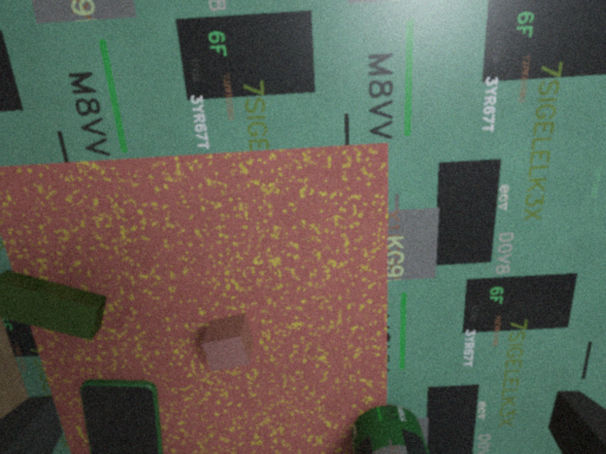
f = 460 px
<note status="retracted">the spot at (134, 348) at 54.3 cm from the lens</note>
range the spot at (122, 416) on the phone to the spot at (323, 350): 19.7 cm
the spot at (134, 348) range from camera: 40.7 cm
